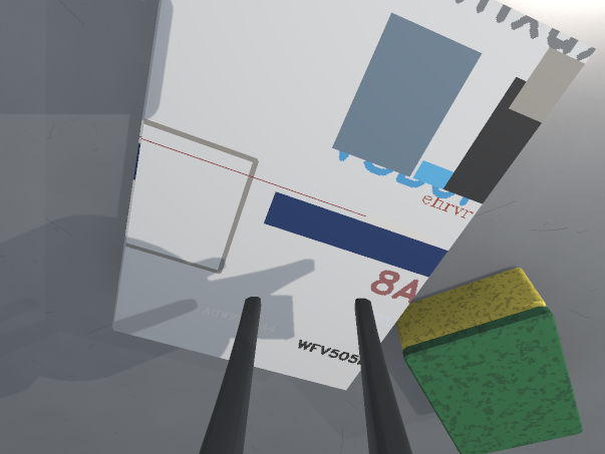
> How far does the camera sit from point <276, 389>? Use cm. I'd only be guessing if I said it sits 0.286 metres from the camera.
23.6
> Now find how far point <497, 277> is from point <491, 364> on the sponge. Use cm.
3.9
